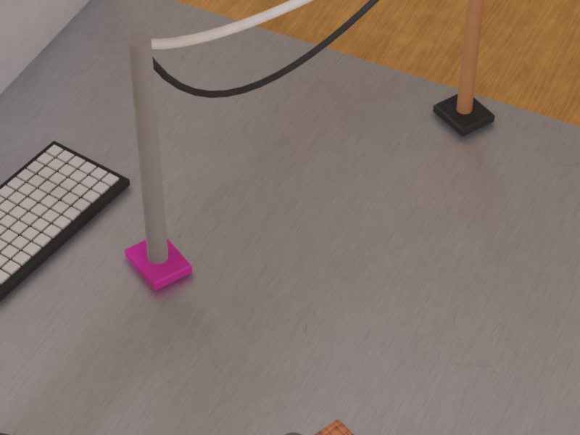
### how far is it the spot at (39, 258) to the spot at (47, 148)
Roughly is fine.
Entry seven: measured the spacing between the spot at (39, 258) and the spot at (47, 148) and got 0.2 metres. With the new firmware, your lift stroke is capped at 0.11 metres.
0.2 metres

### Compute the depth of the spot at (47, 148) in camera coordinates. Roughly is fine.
2.1 metres

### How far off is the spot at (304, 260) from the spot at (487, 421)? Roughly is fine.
0.3 metres

